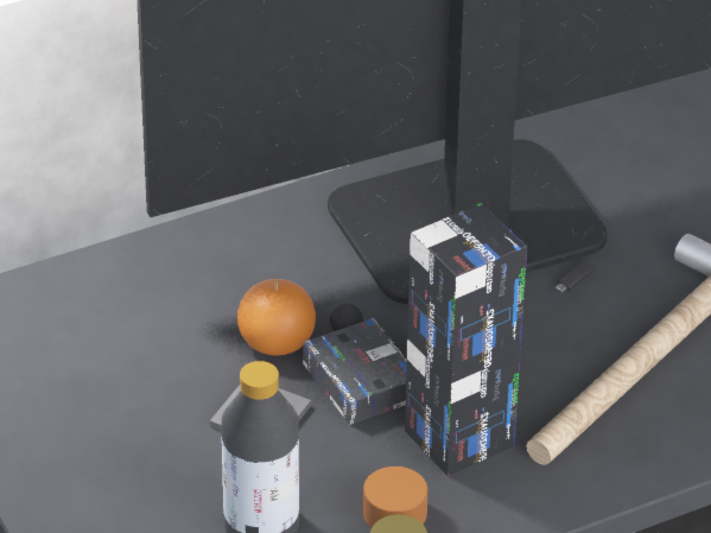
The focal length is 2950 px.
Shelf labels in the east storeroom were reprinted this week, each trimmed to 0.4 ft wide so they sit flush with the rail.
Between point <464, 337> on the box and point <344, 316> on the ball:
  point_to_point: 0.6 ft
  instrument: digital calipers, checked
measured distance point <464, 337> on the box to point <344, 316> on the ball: 0.6 ft
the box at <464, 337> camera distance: 6.3 ft
